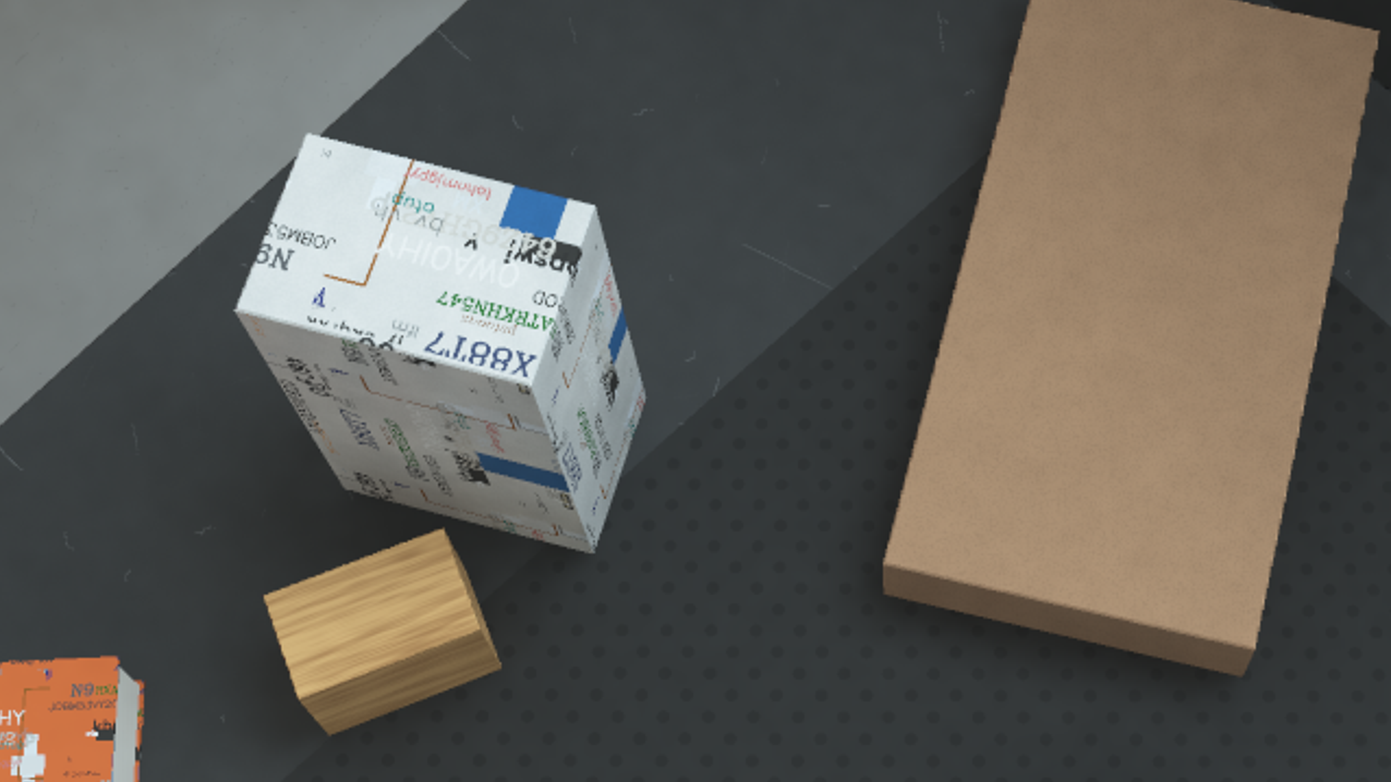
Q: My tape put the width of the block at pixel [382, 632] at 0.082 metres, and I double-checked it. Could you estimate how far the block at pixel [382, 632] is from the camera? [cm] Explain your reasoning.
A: Physical span = 8.2 cm (your figure)
Edge pixels: (289, 668), (474, 598)
Span in pixels = sqrt((474 - 289)**2 + (668 - 598)**2) = 198 px
Focal length ~ 2520 px
Distance from the camera = focal length * physical span / span in pixels = 2520 * 8.2 / 198 = 104.4 cm
